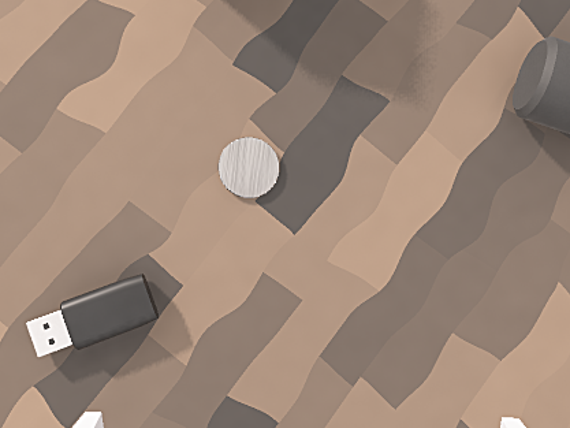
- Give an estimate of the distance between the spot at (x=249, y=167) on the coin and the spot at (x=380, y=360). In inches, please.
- Approx. 3.2 inches
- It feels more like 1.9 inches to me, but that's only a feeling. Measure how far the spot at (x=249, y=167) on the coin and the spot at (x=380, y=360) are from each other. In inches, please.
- Approx. 3.2 inches
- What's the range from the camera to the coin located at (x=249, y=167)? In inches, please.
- Approx. 8.7 inches
